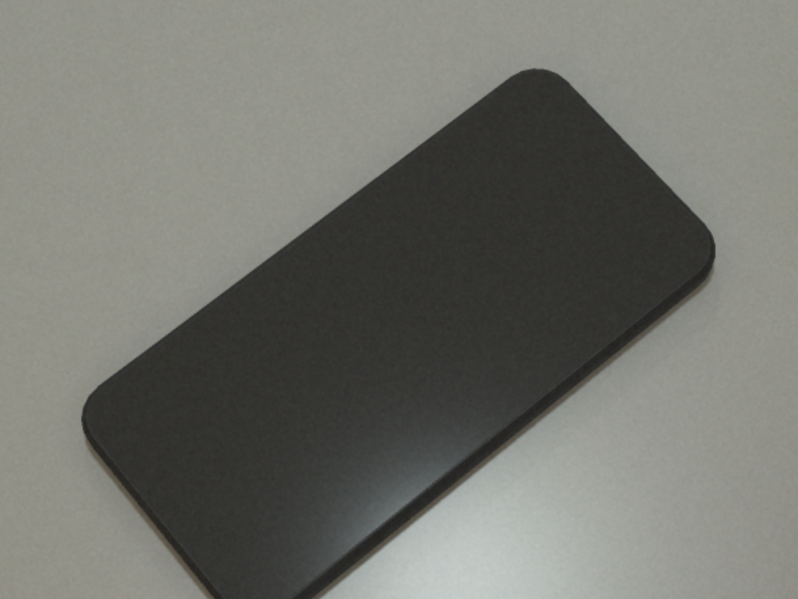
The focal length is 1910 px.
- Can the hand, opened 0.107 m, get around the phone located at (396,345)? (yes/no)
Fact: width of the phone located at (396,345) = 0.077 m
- yes
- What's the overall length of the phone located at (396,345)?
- 0.158 m
